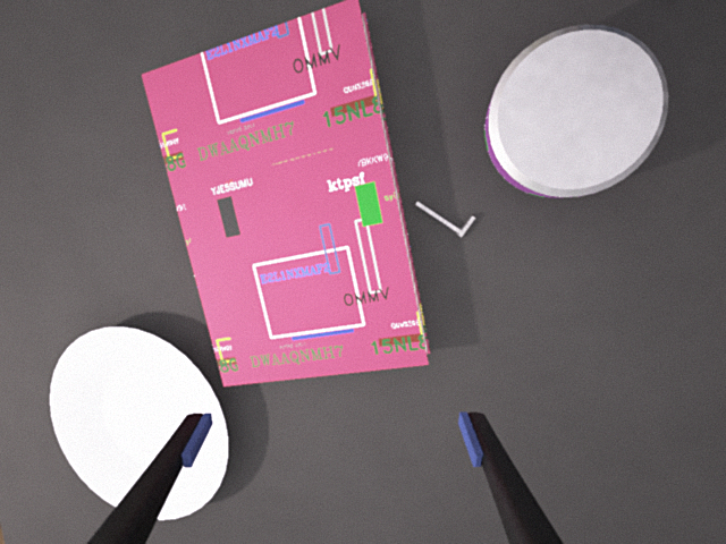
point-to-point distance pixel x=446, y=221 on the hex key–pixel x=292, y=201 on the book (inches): 4
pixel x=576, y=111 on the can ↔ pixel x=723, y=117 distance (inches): 3.5
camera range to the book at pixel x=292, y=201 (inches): 10.1
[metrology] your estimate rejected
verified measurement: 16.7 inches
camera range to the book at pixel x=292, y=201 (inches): 16.7
